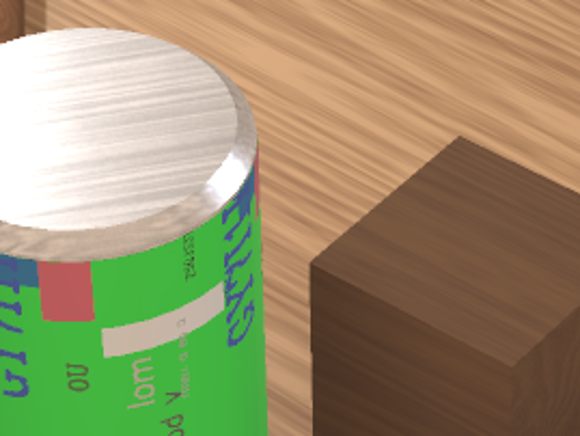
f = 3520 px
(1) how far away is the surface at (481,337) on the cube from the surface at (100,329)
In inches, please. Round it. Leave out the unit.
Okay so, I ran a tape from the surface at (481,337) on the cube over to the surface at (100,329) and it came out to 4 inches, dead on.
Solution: 4
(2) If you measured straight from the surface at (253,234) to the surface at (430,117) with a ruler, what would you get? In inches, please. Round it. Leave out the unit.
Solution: 8
